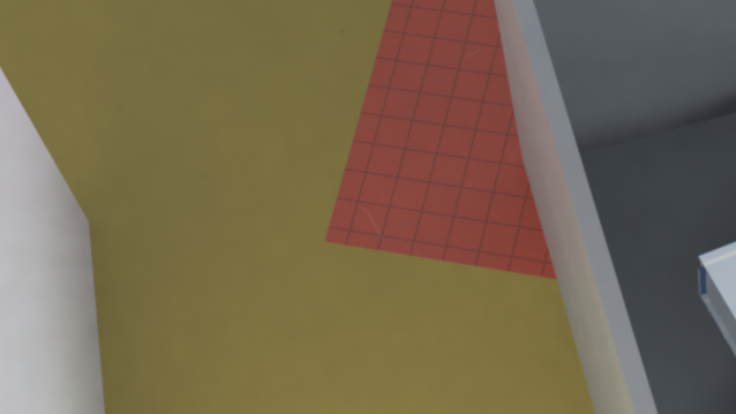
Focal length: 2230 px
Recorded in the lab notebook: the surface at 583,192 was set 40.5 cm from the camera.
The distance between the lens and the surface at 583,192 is 40.5 cm.
